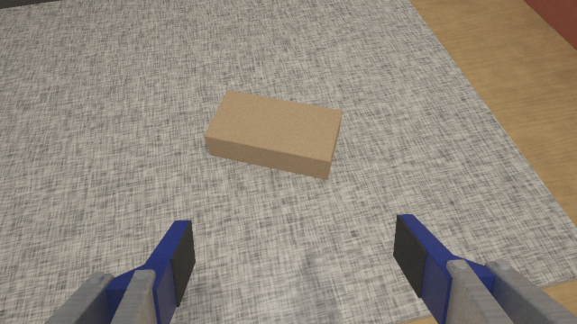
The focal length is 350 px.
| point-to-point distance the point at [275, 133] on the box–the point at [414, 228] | 0.217m |
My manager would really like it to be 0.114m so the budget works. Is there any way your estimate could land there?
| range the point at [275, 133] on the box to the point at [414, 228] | 0.217m |
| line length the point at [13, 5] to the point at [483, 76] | 1.427m |
